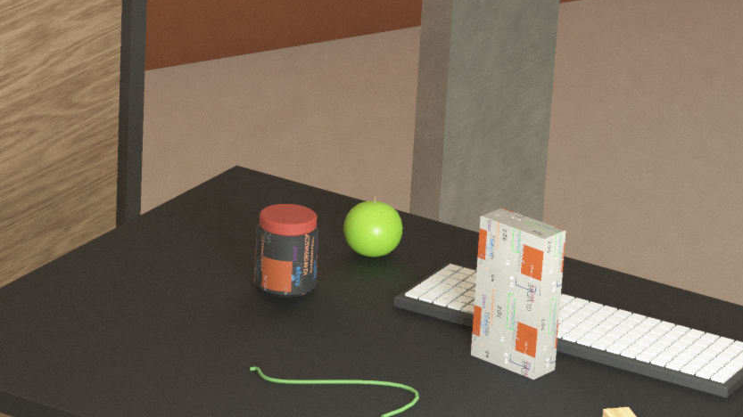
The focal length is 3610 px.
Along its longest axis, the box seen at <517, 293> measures 0.18 metres.
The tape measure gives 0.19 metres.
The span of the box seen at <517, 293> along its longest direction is 0.19 metres.
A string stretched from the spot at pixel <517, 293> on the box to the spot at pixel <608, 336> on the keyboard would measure 0.17 metres.
